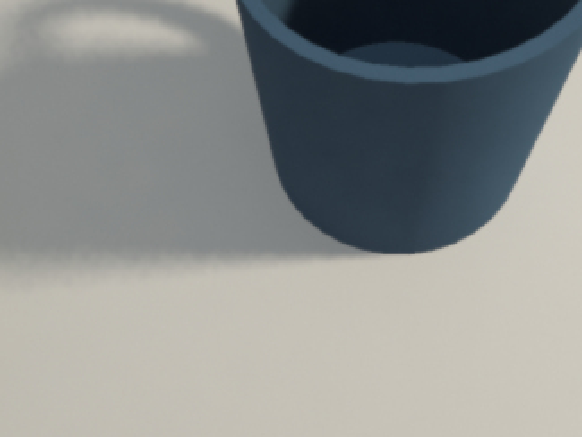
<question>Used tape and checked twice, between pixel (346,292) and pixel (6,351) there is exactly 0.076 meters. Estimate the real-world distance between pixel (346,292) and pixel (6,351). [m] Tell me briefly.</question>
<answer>From what you told me, 0.076 meters.</answer>
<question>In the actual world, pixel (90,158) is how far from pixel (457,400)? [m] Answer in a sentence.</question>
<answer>I get 0.101 meters.</answer>
